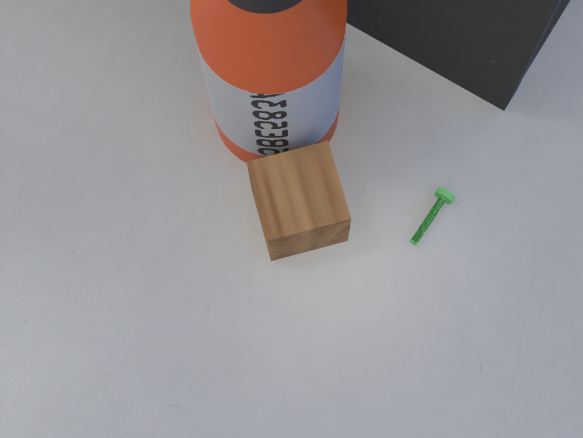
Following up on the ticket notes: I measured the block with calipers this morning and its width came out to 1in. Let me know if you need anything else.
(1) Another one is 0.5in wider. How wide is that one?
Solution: 1.5in
